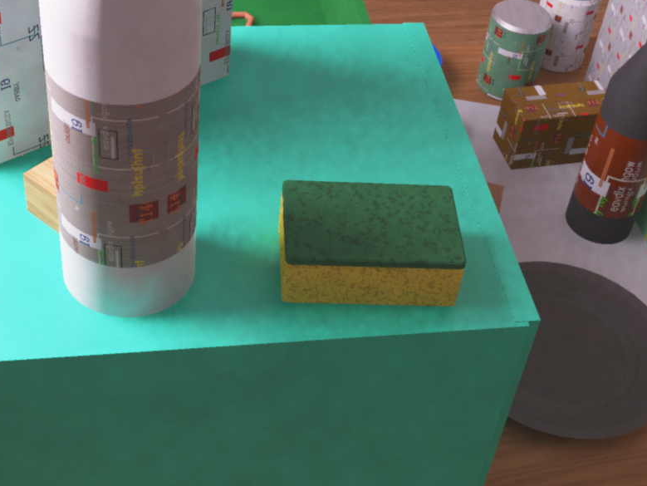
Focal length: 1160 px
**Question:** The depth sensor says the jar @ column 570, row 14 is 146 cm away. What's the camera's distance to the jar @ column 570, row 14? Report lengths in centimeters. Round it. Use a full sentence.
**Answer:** In camera coordinates, the jar @ column 570, row 14 has a depth of 146 cm.

